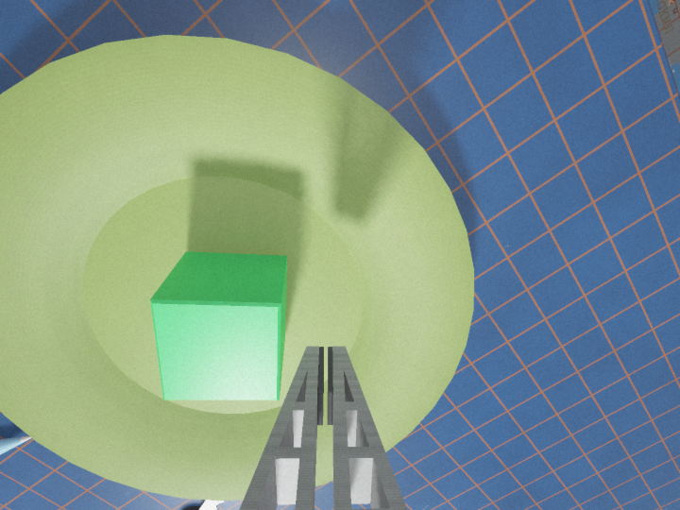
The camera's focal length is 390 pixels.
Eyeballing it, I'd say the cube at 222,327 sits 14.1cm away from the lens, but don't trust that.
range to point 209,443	16.4cm.
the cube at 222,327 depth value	10.8cm.
